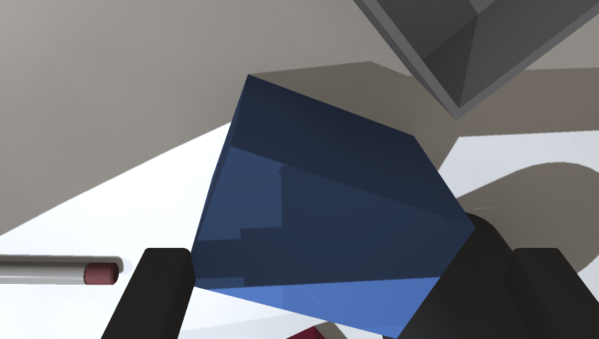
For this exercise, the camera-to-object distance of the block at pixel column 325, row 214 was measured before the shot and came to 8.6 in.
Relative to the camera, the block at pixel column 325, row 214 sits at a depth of 8.6 in.
